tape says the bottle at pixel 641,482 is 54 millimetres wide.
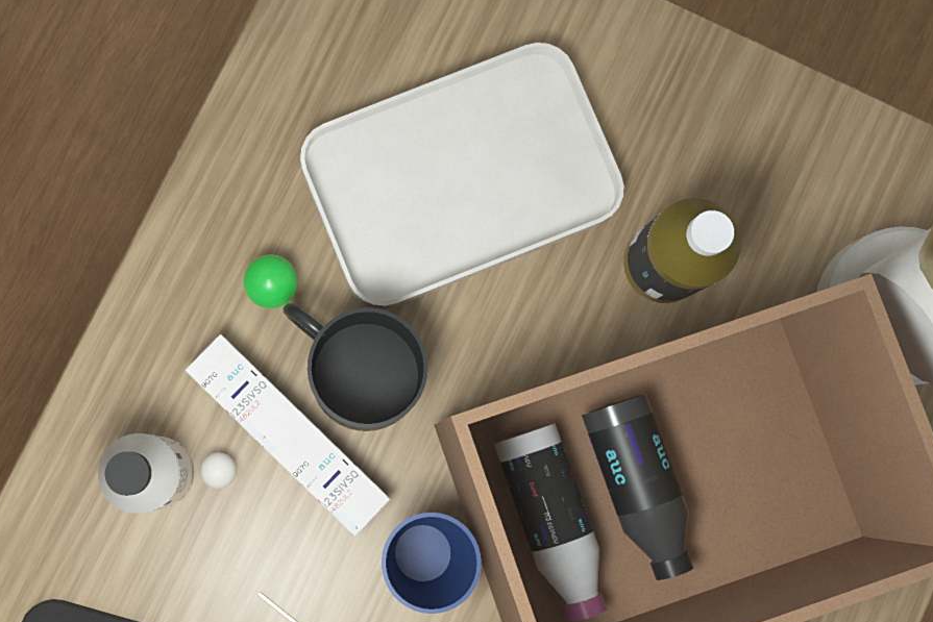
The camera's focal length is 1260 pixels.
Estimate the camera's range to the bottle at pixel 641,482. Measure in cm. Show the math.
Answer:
True size ≈ 5.4 cm (from the question)
Edges: (612, 501), (676, 478)
Apparent size = √((676 - 612)² + (501 - 478)²) = 68 px
Distance = focal length × true size / apparent size = 1260 × 5.4 / 68 = 100.1 cm
